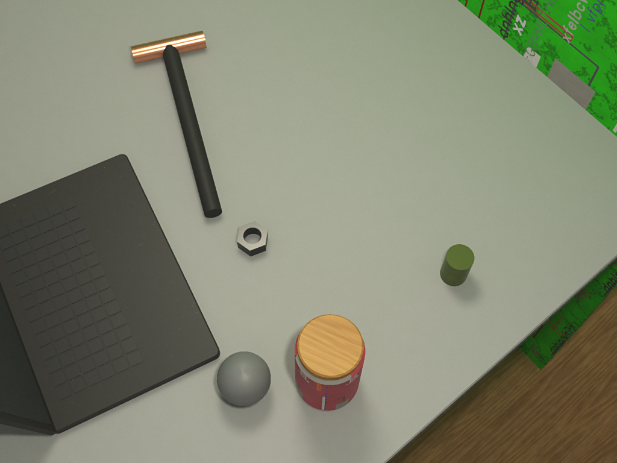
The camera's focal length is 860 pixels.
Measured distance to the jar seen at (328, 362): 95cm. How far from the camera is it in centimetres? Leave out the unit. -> 95
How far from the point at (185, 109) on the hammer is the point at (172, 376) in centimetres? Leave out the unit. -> 39
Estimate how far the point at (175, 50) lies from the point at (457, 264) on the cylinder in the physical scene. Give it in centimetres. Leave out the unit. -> 53.2
